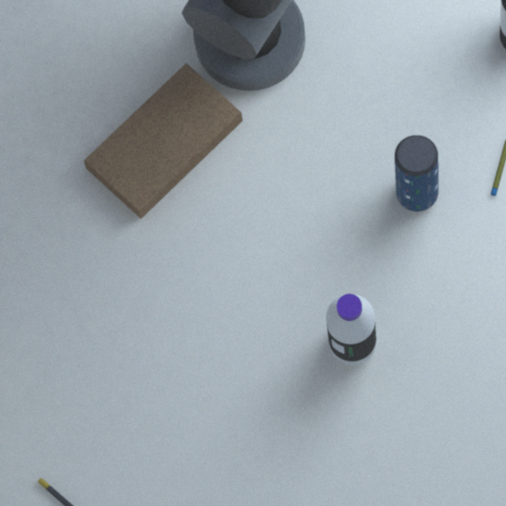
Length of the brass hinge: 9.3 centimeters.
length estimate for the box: 18 centimeters
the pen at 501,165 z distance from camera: 383 centimeters
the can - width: 5 centimeters
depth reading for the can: 369 centimeters
